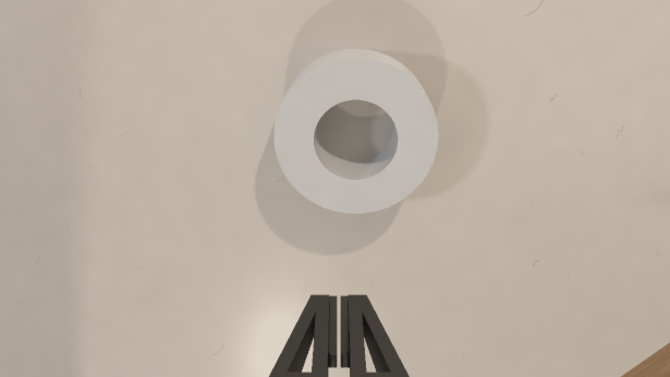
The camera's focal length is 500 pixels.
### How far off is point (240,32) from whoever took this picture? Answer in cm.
about 19.1 cm

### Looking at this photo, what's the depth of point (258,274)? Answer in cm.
about 23.8 cm

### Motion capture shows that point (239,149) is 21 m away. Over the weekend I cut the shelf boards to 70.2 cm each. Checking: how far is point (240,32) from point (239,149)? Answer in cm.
about 4.8 cm

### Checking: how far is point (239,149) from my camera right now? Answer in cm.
About 21.1 cm, going by the photo. Is 21 m a typo?

